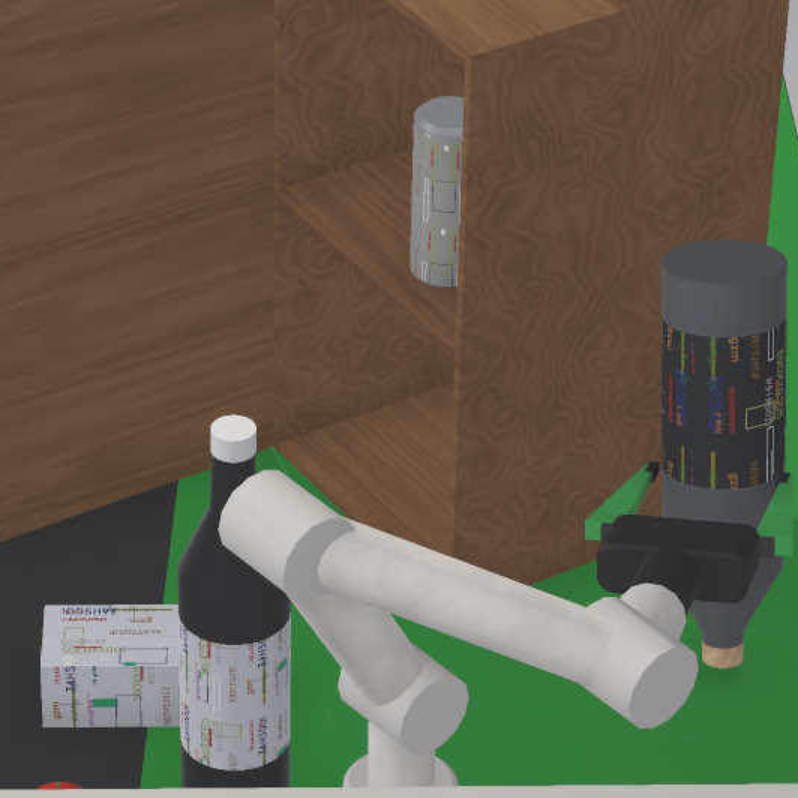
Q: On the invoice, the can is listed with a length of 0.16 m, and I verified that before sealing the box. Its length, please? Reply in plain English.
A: It's 0.16 m, as stated.
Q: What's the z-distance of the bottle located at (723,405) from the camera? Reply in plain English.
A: That's 2.96 m.
